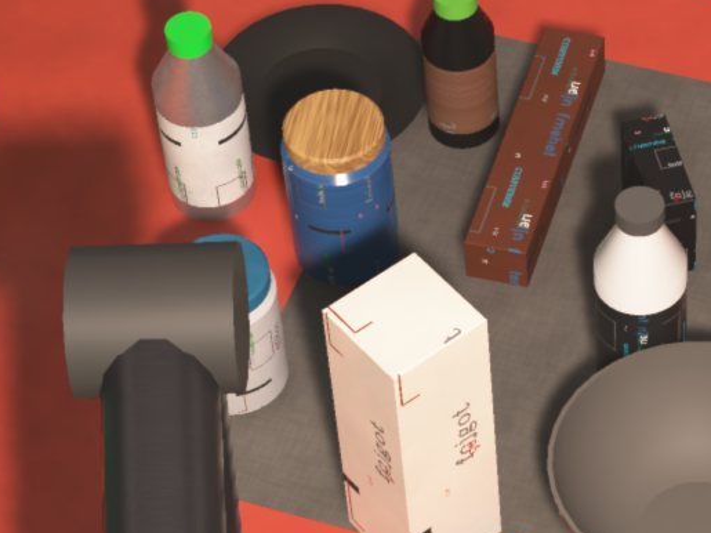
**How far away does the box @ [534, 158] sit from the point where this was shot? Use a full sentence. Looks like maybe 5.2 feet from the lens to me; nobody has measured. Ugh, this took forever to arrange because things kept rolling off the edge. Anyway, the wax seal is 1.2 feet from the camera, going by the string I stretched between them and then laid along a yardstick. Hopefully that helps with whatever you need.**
The distance from the camera to the box @ [534, 158] is 7.1 feet.

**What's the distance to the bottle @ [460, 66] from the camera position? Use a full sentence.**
Relative to the camera, the bottle @ [460, 66] sits at a depth of 7.1 feet.

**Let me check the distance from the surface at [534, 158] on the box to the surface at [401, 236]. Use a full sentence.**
A straight line from the surface at [534, 158] on the box to the surface at [401, 236] would be 0.3 feet long.

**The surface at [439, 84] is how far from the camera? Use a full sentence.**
The range from the camera to the surface at [439, 84] is 7.2 feet.

